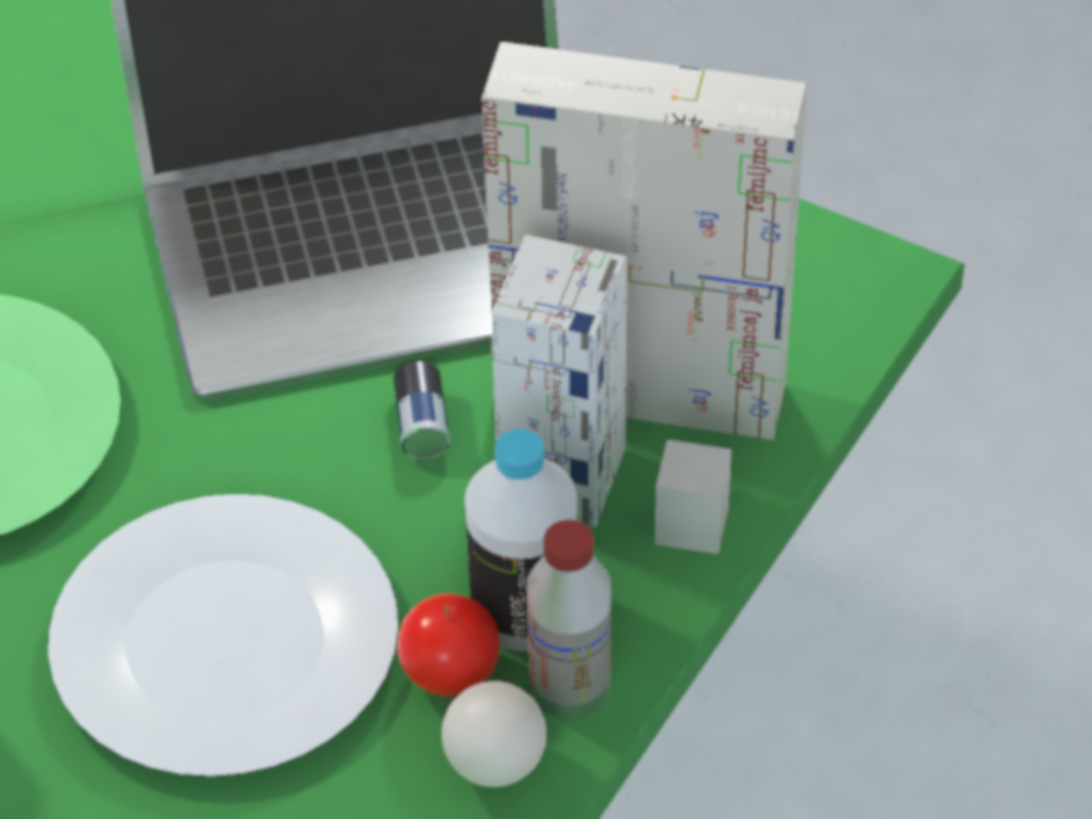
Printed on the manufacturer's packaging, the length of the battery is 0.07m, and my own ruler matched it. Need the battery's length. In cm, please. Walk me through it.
Physical size = 7.0 cm (from the question)
There's nothing to calculate: the length is 7.0 cm.
